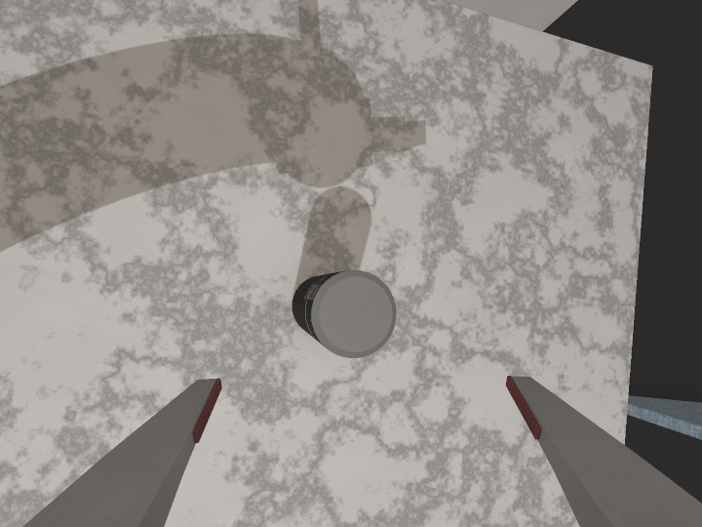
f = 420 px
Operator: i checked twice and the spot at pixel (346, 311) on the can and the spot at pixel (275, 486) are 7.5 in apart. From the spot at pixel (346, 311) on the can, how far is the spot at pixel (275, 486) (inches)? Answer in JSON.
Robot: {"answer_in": 7.5}
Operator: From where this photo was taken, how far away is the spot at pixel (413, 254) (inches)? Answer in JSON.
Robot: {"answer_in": 14.5}
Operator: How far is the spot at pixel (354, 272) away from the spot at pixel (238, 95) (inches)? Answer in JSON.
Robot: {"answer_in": 7.9}
